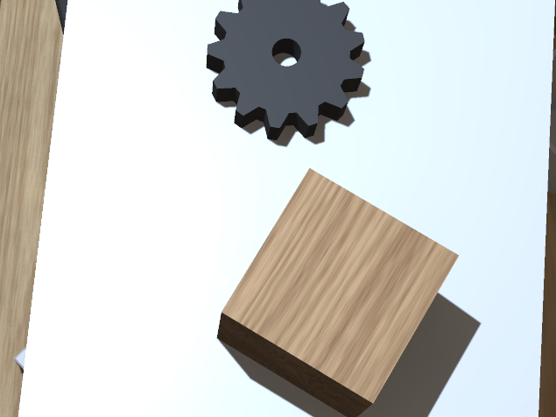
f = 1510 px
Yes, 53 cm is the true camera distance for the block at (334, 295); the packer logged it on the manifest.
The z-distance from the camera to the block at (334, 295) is 53 cm.
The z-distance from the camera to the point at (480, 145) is 61 cm.
